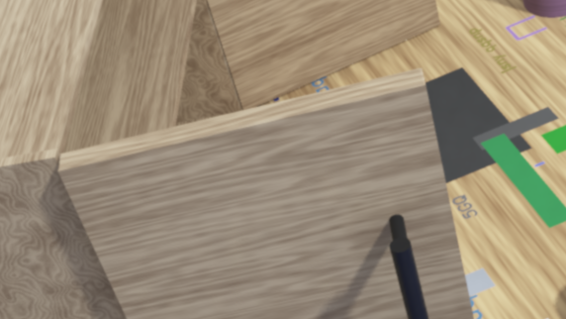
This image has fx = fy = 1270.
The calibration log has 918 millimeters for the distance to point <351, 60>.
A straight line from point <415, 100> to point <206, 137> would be 84 millimeters long.
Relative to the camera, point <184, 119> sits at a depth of 910 millimeters.
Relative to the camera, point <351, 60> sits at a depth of 918 millimeters.
